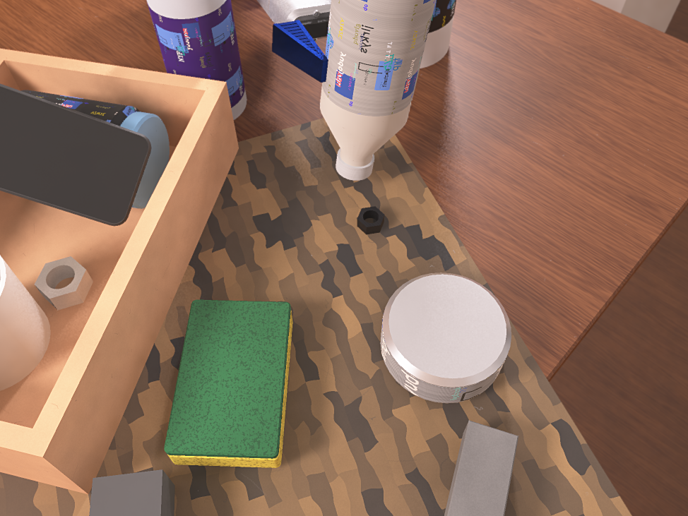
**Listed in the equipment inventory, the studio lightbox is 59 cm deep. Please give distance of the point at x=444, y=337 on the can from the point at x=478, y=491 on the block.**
About 9.5 cm

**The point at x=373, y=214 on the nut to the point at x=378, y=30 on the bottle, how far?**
About 16.2 cm

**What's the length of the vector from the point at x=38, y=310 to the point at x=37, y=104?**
About 14.2 cm

